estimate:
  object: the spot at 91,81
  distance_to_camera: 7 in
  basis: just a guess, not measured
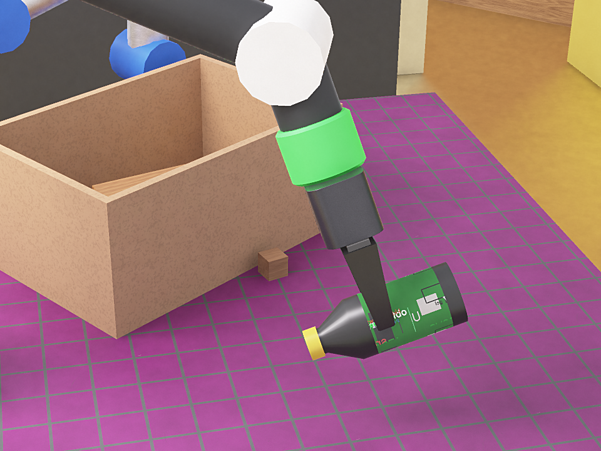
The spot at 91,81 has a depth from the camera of 81 in.
